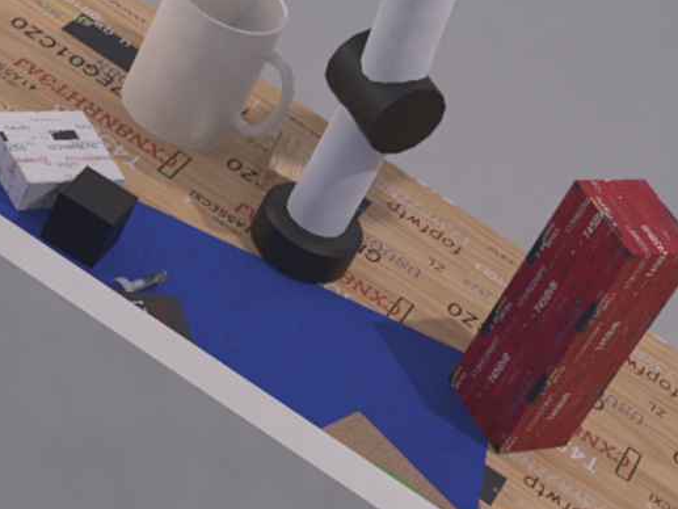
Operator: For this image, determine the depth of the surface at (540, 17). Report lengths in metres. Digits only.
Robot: 3.91
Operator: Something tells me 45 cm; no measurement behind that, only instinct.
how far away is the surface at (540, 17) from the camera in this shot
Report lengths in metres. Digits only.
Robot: 3.91
